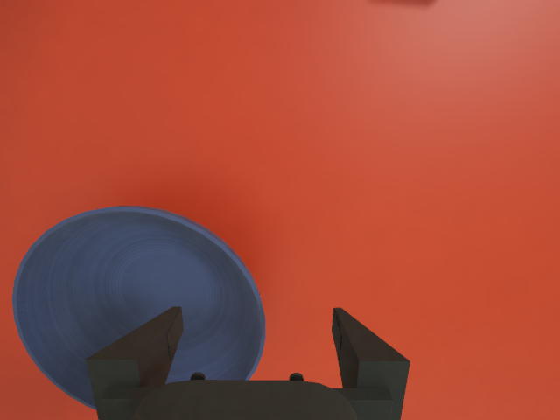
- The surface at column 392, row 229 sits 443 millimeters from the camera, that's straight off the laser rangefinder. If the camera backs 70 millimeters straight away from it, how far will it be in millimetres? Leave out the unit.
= 513
